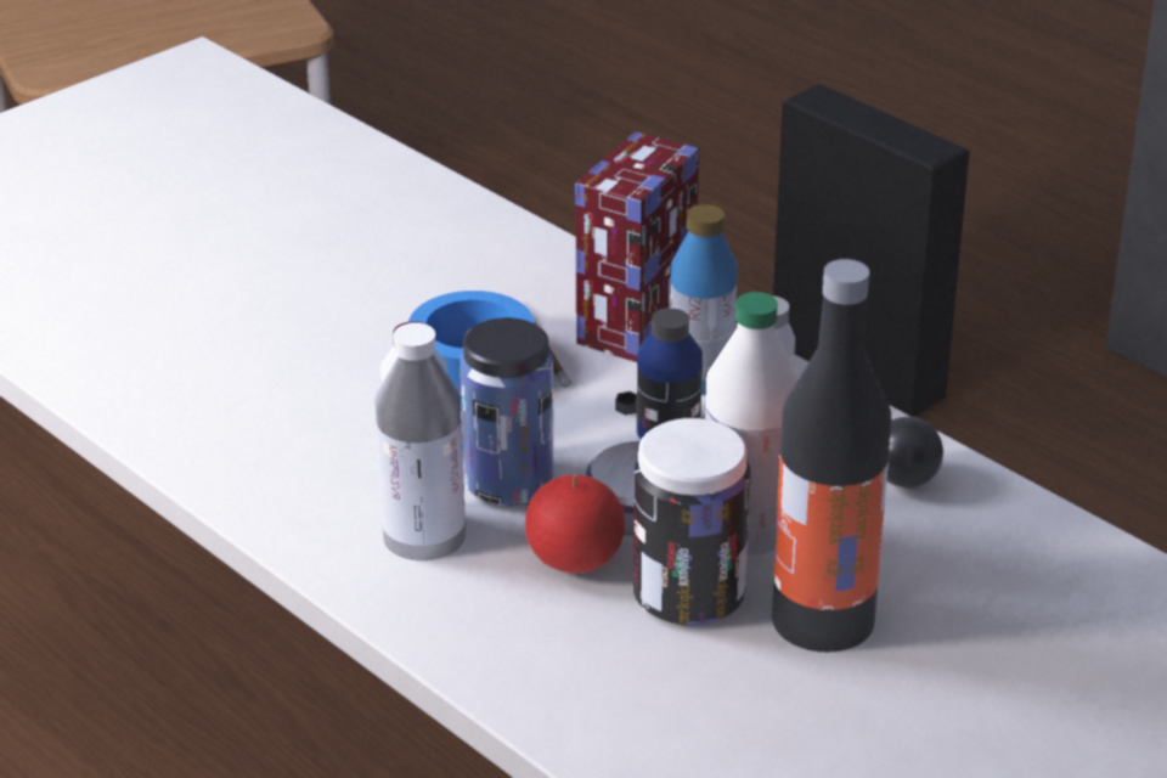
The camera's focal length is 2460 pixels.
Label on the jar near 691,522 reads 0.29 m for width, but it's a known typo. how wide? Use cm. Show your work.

Depth ≈ 177.2 cm
Opposite edges: (634, 519), (748, 524)
Size in pixels = √((748 − 634)² + (524 − 519)²) = 114 px
True size = depth × size in pixels ÷ focal length = 177.2 × 114 ÷ 2460 = 8.2 cm
